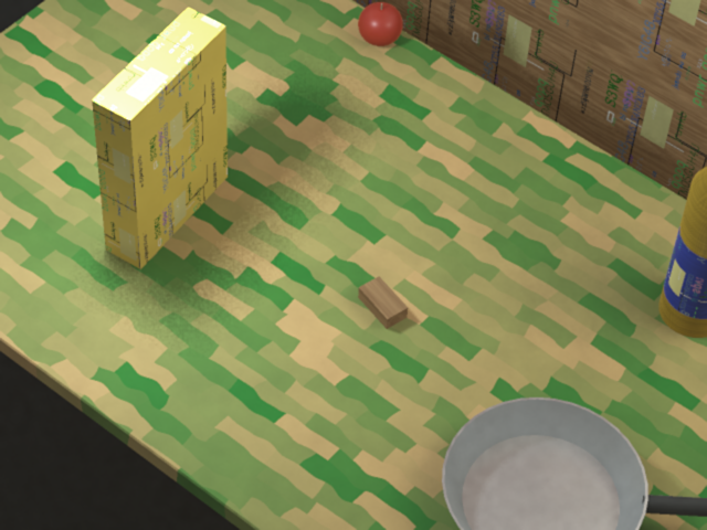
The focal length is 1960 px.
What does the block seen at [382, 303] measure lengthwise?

6 cm.

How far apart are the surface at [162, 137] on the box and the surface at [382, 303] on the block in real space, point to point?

About 35 cm.

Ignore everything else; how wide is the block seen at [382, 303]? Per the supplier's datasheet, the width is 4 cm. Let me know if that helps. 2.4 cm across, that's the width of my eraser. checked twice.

Using the given value, 4 cm.

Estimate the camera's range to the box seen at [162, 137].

Depth: 255 cm.

